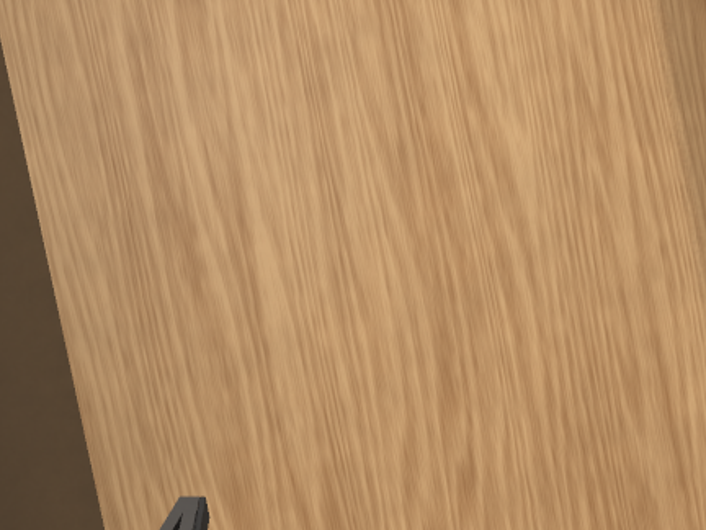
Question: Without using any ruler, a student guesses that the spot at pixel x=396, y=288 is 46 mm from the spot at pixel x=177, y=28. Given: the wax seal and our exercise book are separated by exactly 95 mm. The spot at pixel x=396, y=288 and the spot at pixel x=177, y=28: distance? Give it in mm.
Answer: 317 mm

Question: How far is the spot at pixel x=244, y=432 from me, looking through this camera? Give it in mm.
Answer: 872 mm

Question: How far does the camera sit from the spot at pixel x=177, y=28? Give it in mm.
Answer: 833 mm

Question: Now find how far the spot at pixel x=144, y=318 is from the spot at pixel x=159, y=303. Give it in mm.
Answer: 19 mm

